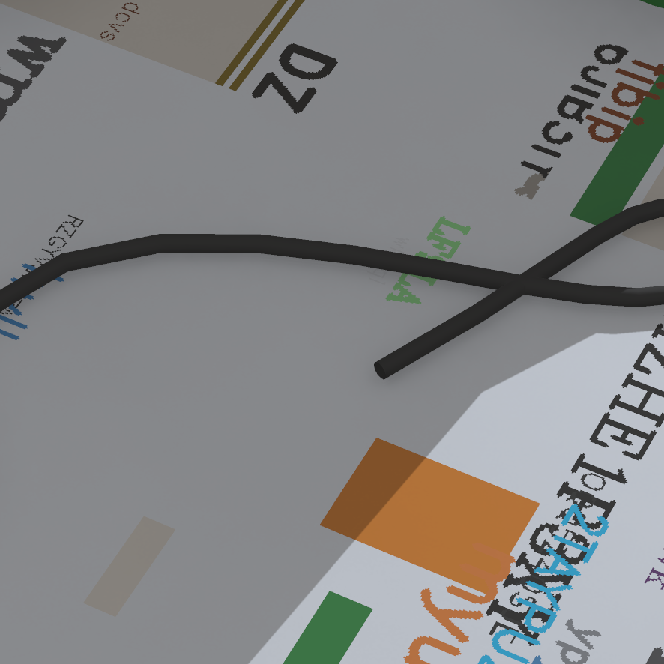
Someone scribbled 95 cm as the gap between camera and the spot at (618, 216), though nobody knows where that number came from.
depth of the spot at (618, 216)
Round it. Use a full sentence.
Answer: The camera is separated from the spot at (618, 216) by 86 cm.
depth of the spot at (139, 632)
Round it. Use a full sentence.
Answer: The spot at (139, 632) is at a depth of 77 cm.
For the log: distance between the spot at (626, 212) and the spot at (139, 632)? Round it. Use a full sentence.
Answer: Taking depth into account, the spot at (626, 212) and the spot at (139, 632) are 18 cm apart.
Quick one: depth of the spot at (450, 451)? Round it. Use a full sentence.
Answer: In camera coordinates, the spot at (450, 451) has a depth of 81 cm.
